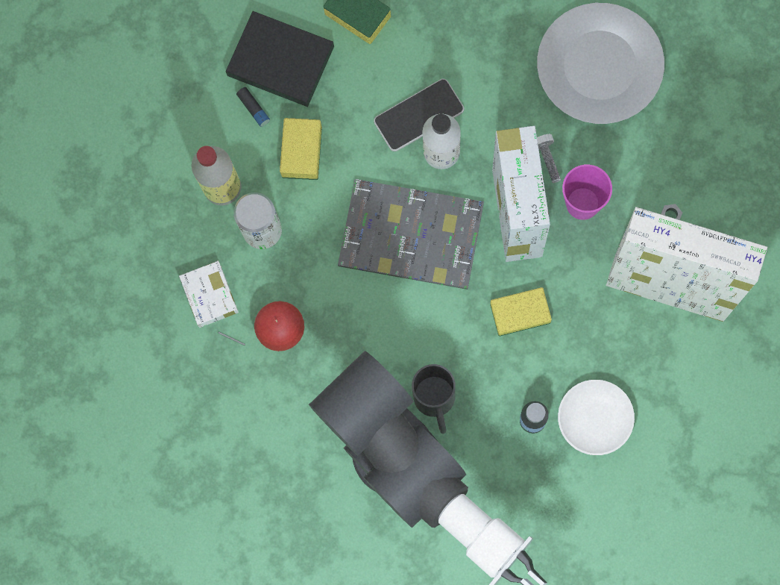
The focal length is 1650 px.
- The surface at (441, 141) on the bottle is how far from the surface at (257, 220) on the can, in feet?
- 1.1 feet
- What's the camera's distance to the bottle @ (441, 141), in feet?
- Roughly 8.7 feet from the viewpoint.
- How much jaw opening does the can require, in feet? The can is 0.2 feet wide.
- 0.2 feet
